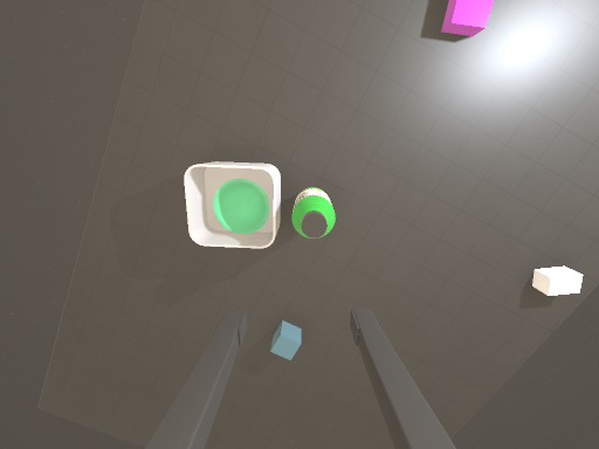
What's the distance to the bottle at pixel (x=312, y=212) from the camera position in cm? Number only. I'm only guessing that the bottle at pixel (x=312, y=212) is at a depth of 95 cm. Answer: 30
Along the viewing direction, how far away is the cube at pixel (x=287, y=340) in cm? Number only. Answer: 43.4
